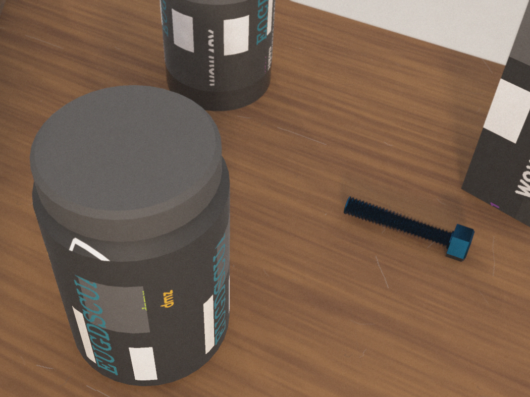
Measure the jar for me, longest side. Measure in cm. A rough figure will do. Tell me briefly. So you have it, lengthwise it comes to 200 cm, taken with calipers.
About 12 cm, going by the photo. Is 200 cm a typo?
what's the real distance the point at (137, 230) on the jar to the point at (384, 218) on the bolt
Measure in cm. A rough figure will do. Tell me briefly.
I'd say 17 cm.
